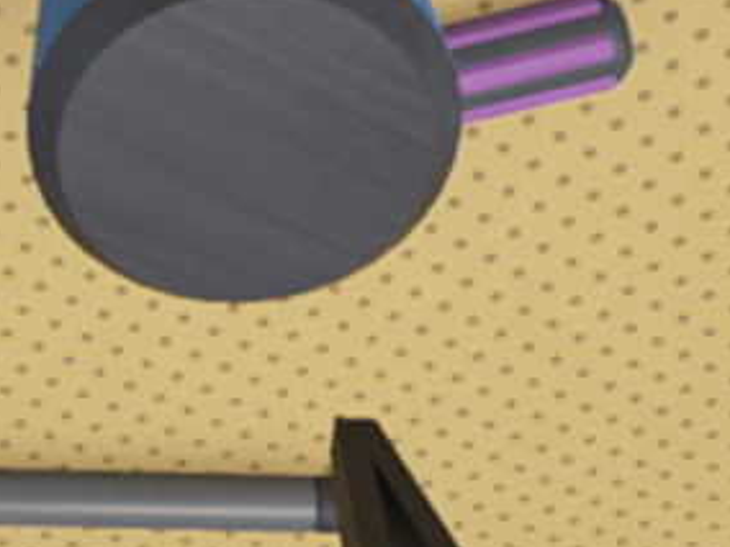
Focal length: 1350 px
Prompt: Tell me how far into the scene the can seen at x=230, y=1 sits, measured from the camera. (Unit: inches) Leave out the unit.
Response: 5.8

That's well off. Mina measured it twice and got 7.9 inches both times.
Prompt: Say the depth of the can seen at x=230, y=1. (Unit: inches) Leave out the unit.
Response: 7.9

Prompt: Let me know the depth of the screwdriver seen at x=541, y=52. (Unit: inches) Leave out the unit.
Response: 15.7

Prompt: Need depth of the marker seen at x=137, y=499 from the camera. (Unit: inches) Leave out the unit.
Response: 20.2

